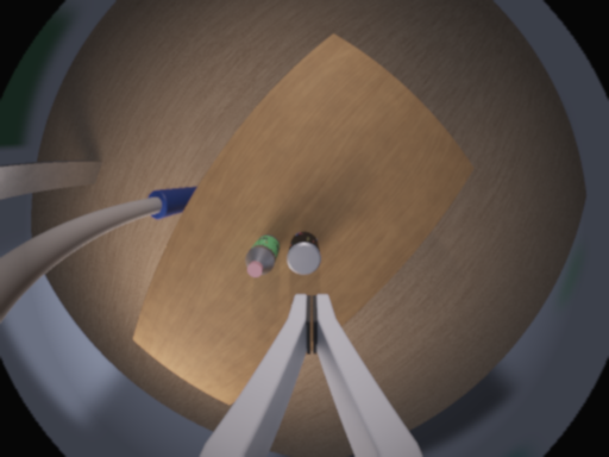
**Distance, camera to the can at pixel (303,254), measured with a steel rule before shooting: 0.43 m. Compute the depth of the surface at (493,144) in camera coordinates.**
1.206 m

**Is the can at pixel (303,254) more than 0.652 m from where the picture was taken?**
no

